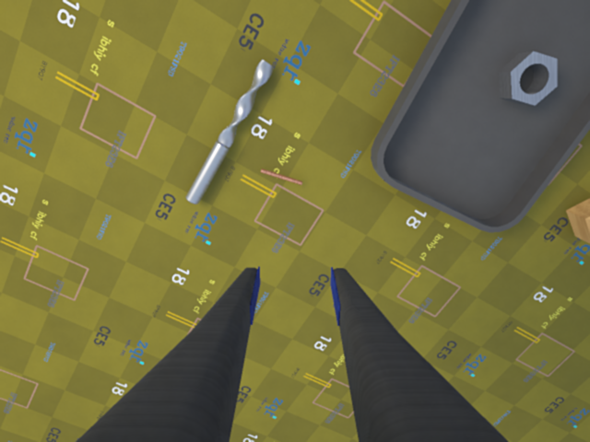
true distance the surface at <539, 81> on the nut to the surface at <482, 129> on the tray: 4.8 centimeters
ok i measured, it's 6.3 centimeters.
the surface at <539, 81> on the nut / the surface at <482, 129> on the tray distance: 6.3 centimeters
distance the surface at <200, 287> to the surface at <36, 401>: 30.1 centimeters
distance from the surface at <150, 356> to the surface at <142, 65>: 35.5 centimeters
